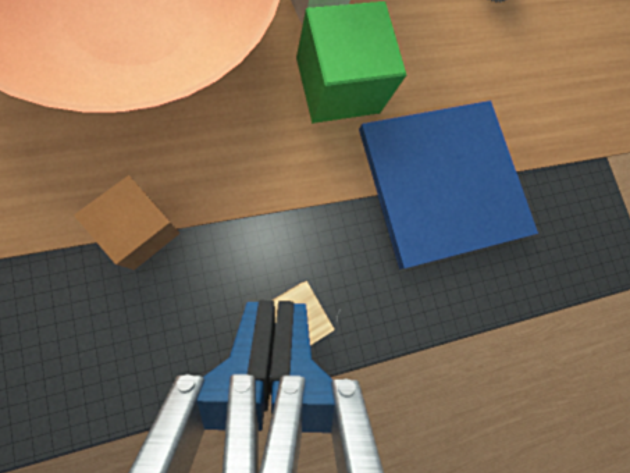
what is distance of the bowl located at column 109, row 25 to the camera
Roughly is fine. about 23cm
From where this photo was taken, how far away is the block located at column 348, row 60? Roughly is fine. about 21cm
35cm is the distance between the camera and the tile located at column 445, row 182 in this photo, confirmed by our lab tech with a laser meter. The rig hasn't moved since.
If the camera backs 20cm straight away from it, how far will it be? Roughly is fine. 55cm
